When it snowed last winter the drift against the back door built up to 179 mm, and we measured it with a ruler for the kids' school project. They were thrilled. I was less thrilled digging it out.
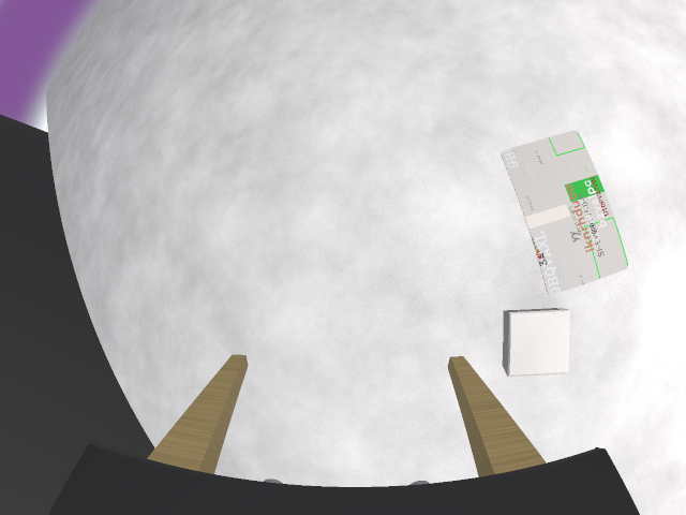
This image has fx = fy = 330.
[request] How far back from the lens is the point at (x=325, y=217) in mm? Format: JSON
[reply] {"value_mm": 208}
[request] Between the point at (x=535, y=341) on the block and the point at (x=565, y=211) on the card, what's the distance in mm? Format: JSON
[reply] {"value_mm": 77}
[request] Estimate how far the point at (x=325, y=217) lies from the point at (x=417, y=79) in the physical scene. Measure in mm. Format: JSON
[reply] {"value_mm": 112}
